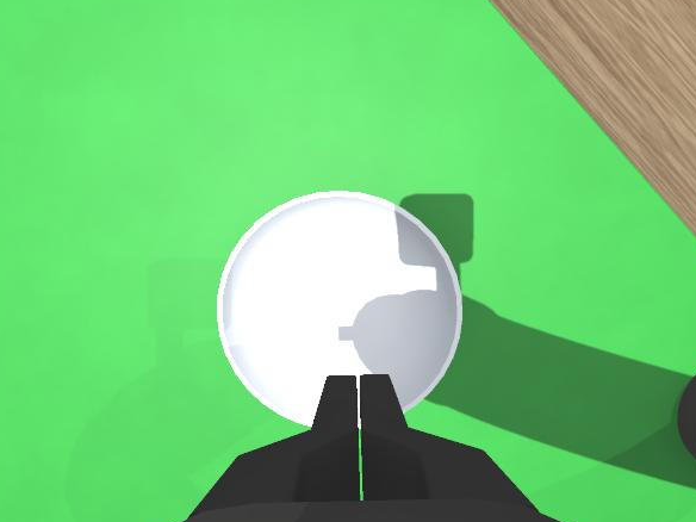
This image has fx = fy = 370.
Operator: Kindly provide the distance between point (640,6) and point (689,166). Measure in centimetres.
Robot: 29.8 cm.
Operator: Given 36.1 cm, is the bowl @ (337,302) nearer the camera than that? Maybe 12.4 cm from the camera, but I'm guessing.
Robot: Yes.
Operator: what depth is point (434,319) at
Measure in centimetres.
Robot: 22.7 cm.
